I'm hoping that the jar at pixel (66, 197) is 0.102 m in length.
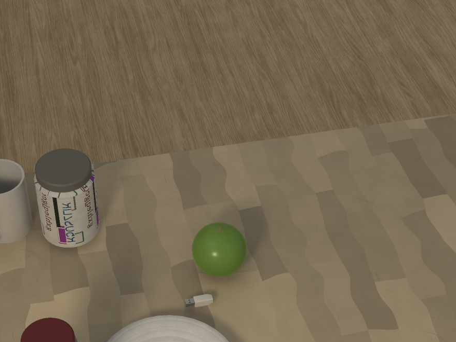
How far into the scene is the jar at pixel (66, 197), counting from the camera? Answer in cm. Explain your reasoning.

True size ≈ 13.8 cm
Opposite edges: (60, 149), (74, 246)
Size in pixels = √((74 - 60)² + (246 - 149)²) = 98 px
Focal length ≈ 900 px
Distance from the camera = focal length · true size / size in pixels = 900 · 13.8 / 98 = 126.7 cm
